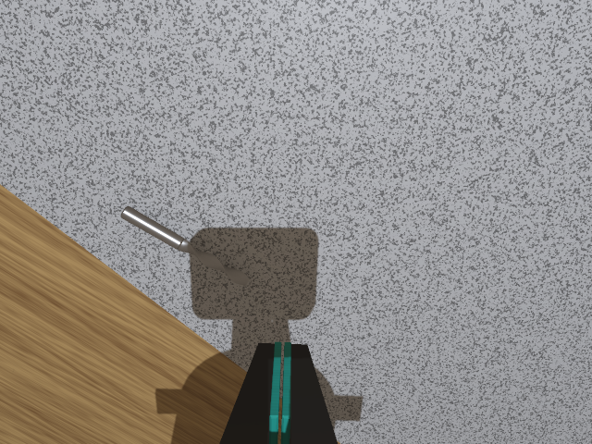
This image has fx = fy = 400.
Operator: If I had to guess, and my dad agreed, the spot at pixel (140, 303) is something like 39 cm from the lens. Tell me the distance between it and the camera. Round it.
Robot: 24 cm
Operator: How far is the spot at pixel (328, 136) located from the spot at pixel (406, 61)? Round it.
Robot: 5 cm
